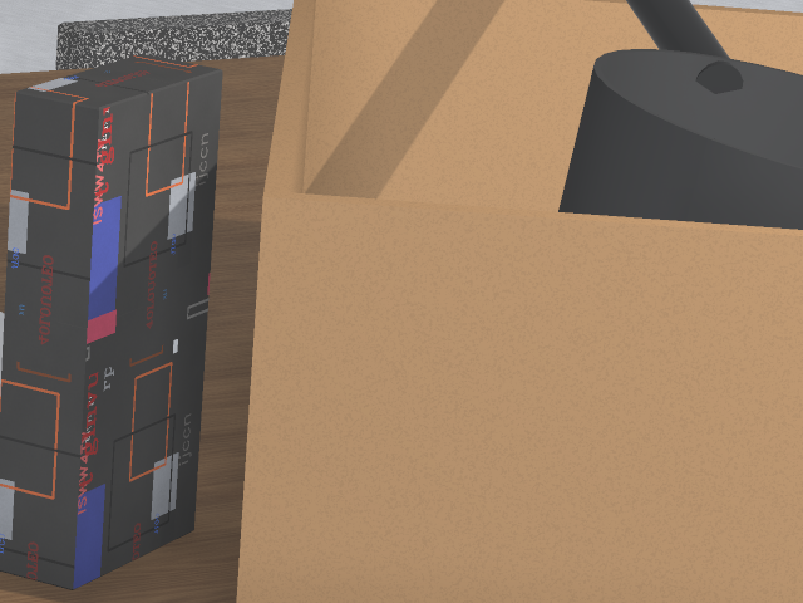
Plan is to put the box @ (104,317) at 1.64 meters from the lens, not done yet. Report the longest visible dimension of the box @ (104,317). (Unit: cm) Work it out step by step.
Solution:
Depth ≈ 160.8 cm
Endpoints: (88, 582), (120, 60)
Size in the image = sqrt((120 - 88)^2 + (582 - 60)^2) = 523 px
Focal length ≈ 4190 px
True size = depth * size in the image / focal length = 160.8 * 523 / 4190 = 20.1 cm
